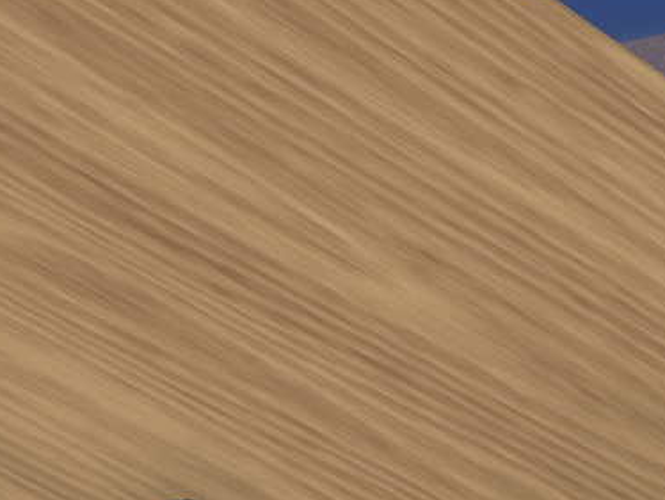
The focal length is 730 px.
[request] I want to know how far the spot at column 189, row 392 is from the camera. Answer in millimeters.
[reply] 334mm.
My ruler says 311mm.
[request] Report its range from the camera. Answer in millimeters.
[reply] 311mm.
